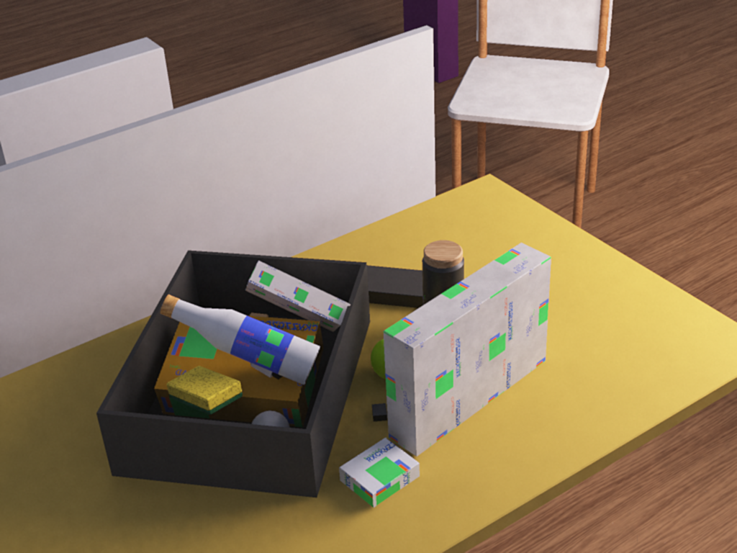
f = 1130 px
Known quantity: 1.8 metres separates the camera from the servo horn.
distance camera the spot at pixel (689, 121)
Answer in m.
4.21 metres
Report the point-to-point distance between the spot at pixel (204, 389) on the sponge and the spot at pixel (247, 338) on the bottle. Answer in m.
0.09 metres
